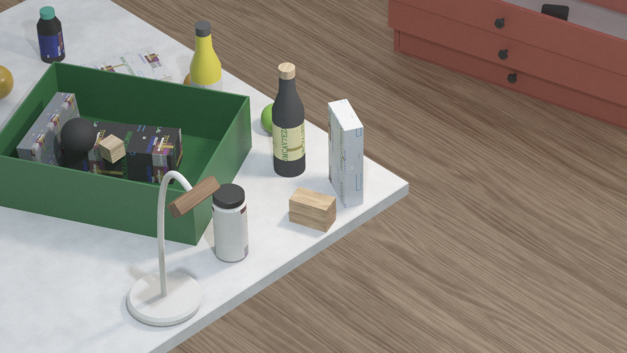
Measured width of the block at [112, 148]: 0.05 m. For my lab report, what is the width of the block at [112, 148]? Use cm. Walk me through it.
Physical size ≈ 5.0 cm (as stated)
No estimate is needed, so the answer is 5.0 cm.
